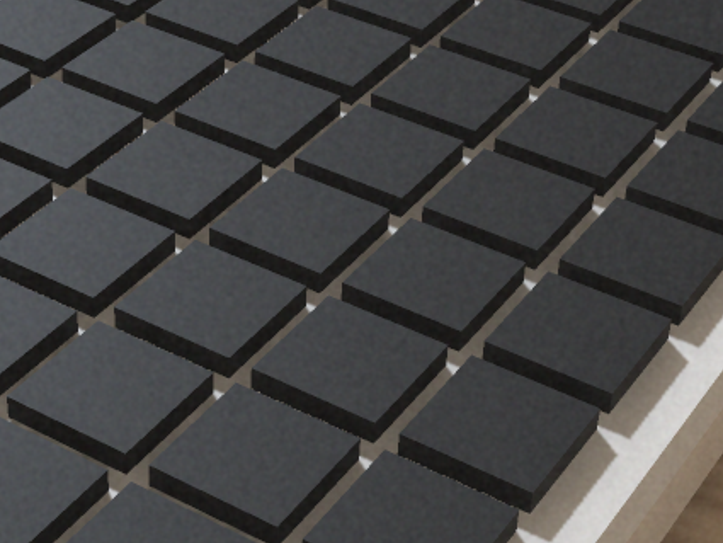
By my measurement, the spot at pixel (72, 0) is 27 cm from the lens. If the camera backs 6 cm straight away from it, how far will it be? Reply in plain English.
Going by the figure you gave, it's 33 cm.
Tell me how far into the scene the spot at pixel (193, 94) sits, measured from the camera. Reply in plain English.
It's 25.7 cm away.
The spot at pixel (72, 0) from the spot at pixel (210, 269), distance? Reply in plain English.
I get 6.7 cm.
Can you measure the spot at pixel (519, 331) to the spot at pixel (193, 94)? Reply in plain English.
6.6 cm
